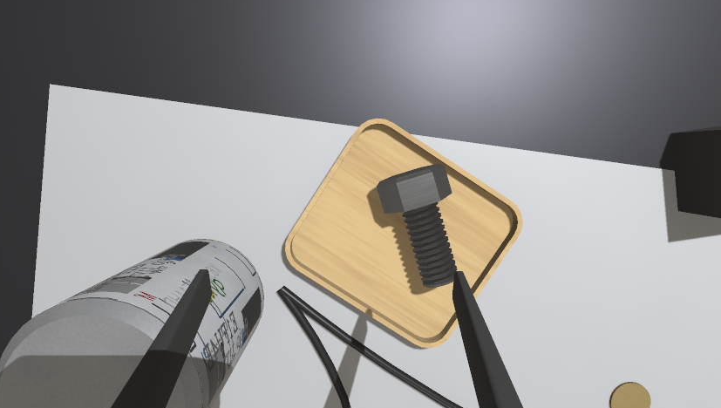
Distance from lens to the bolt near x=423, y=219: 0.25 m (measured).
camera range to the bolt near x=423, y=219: 0.25 m.
